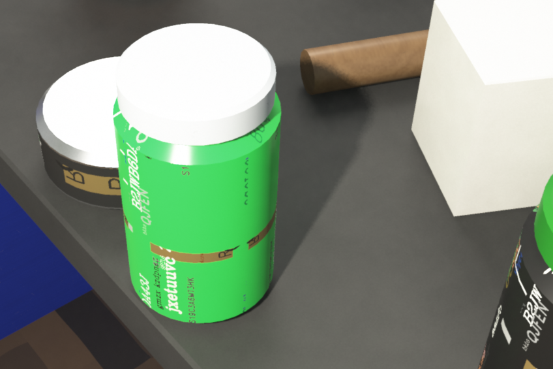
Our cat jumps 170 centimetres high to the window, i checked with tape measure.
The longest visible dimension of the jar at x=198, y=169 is 12 centimetres.
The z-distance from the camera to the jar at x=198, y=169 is 33 centimetres.
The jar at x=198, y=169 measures 6 centimetres across.
